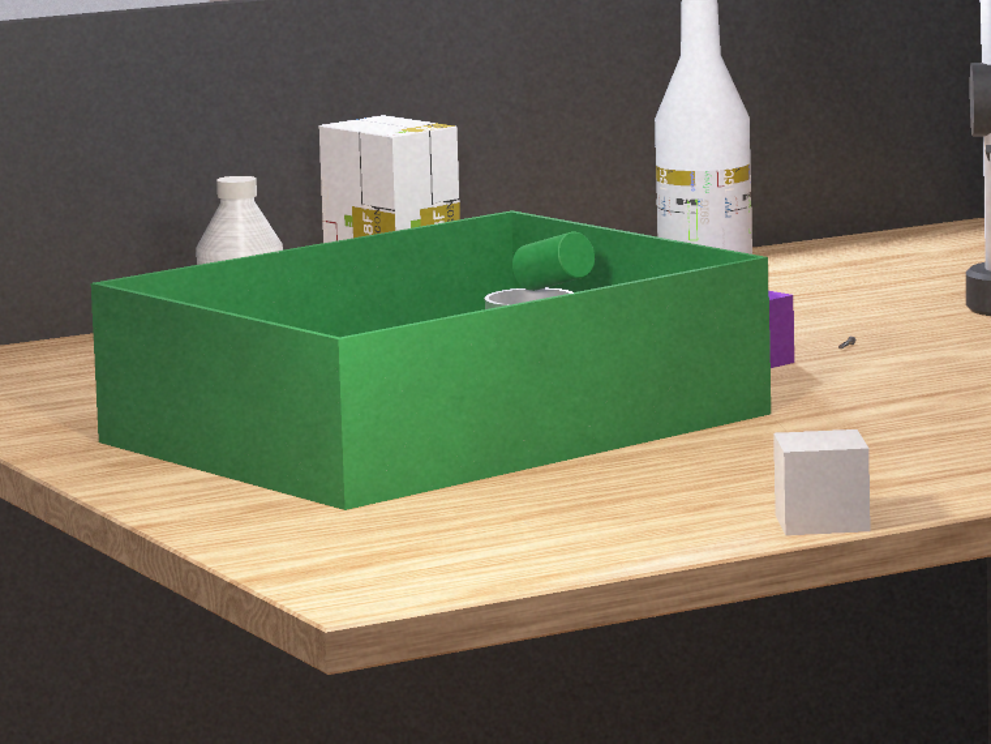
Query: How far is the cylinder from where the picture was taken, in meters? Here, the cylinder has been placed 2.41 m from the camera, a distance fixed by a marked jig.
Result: 2.41
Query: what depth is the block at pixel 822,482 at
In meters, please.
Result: 2.12
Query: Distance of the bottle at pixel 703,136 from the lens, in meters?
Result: 2.53
